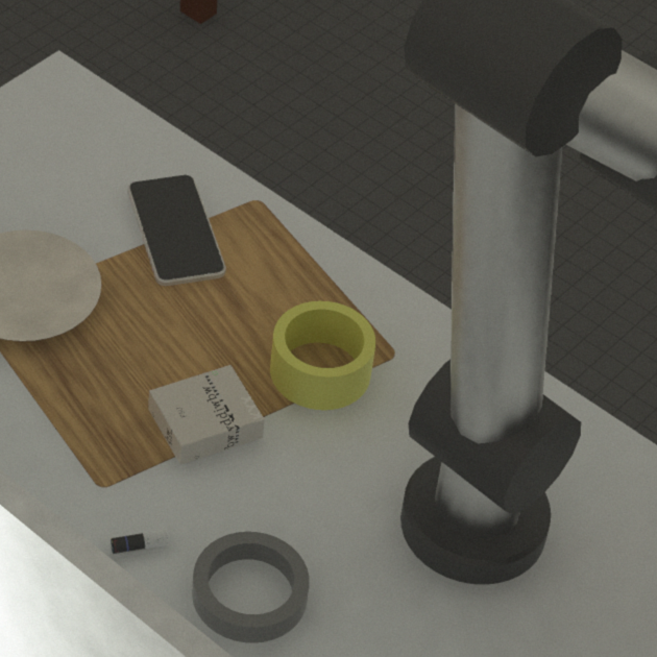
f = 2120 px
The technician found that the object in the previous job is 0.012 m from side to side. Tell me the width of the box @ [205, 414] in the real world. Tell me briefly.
Approximately 0.09 m.

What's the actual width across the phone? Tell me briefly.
Probably around 0.07 m.

